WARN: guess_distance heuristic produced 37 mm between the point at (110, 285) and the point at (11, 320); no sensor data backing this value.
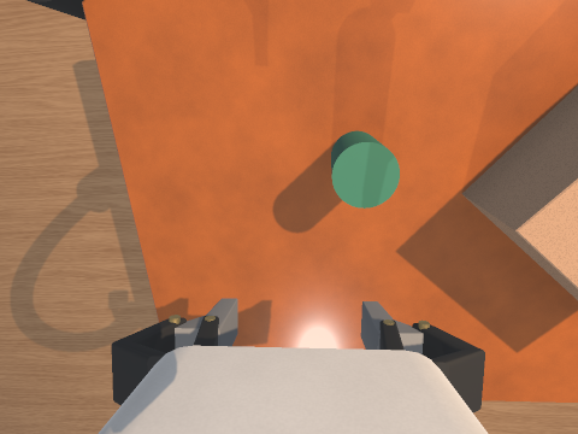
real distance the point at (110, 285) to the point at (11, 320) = 532 mm
